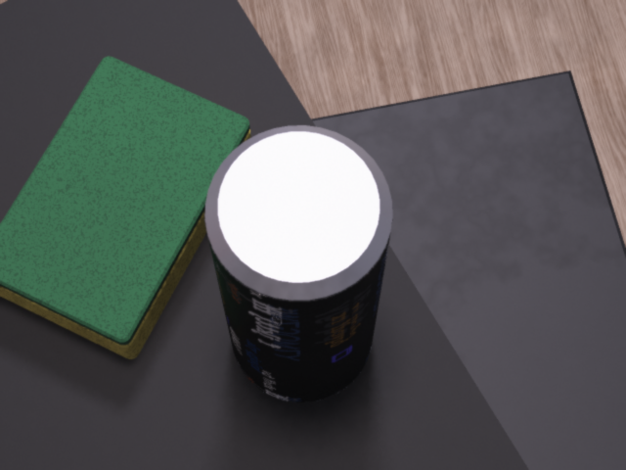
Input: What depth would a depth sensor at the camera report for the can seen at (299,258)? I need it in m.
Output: 0.35m.
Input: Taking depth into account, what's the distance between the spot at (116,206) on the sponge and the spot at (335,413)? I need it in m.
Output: 0.11m.
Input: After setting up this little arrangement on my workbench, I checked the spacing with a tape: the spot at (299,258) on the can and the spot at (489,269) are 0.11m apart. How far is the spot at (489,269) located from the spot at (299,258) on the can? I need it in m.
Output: 0.11m.
